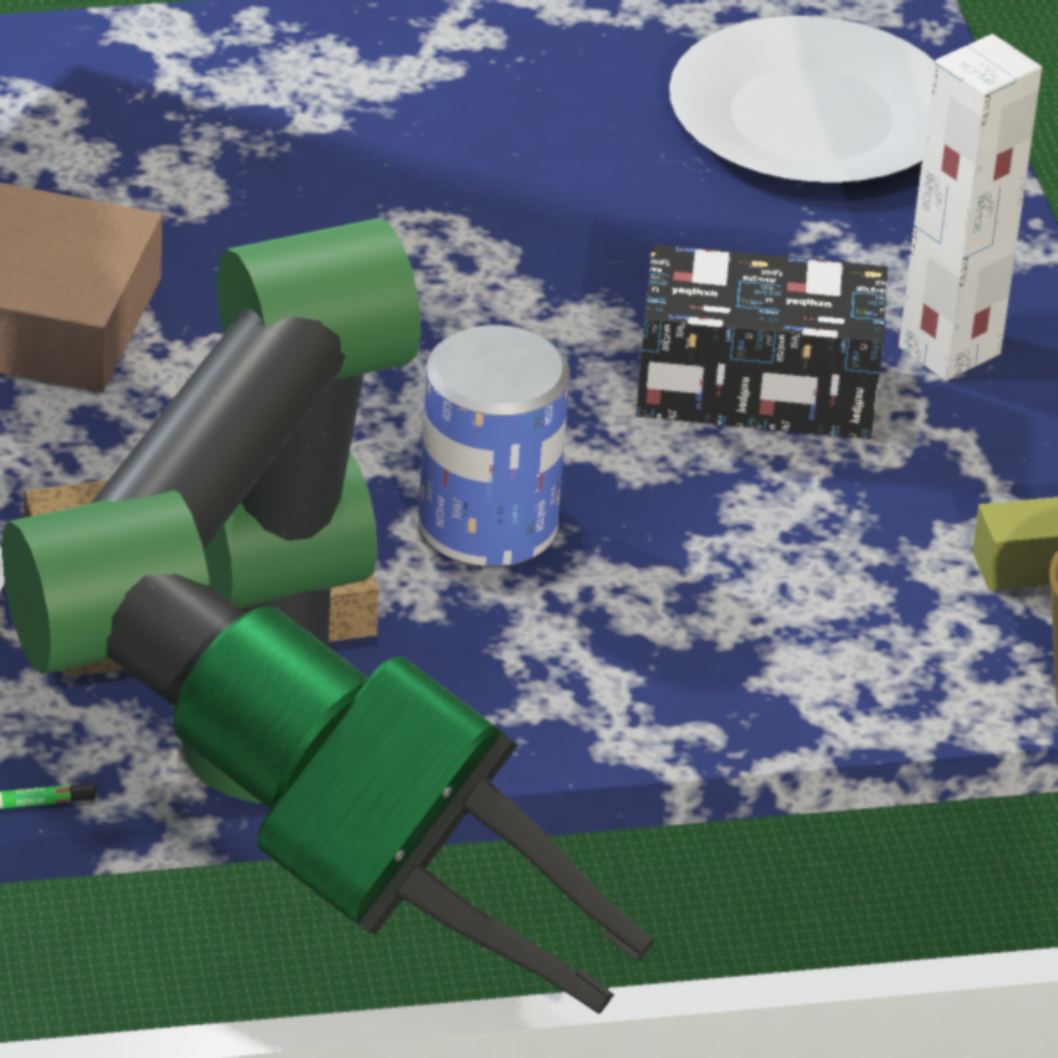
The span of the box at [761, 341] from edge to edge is 0.13 m.
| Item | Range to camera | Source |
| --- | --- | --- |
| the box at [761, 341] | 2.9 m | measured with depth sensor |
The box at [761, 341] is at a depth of 2.9 m.
